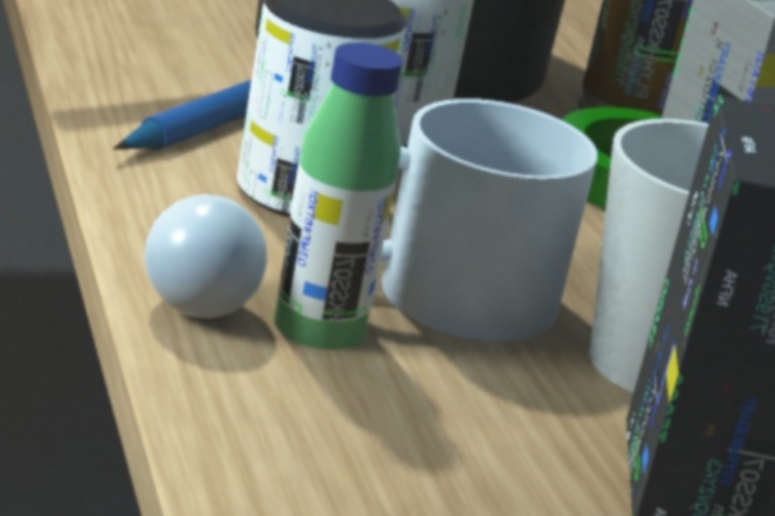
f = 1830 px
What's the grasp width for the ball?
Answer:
55 millimetres
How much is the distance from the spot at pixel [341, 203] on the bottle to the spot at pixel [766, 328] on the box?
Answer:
198 millimetres
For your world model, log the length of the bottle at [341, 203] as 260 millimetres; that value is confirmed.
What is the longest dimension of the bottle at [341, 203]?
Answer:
260 millimetres
